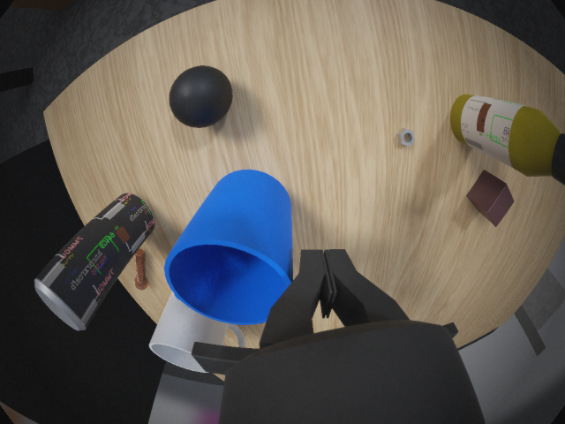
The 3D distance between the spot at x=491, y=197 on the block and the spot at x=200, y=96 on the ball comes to 25.9 centimetres.
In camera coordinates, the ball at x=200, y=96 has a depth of 10.1 centimetres.
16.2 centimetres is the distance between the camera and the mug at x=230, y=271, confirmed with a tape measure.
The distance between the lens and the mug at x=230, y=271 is 16.2 centimetres.
